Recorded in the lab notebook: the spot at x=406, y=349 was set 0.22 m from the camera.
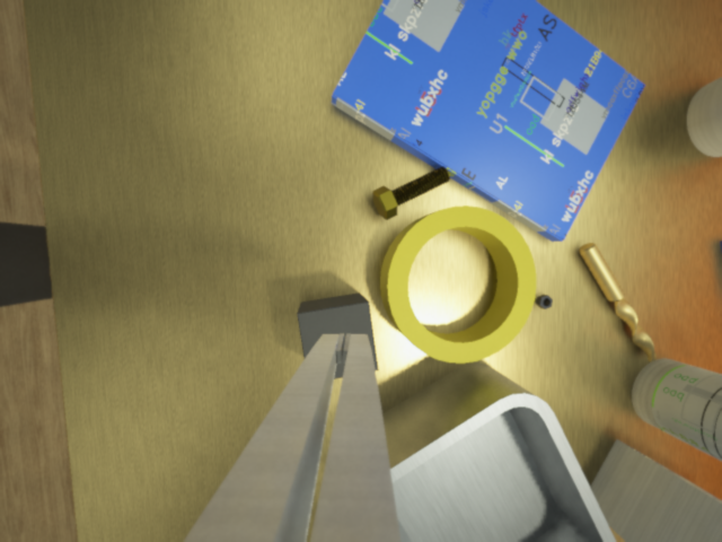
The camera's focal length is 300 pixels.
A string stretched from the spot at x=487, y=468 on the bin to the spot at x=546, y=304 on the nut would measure 0.13 m.
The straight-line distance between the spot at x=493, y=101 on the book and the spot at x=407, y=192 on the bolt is 0.09 m.
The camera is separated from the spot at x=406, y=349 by 0.22 m.
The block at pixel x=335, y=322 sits 0.17 m from the camera.
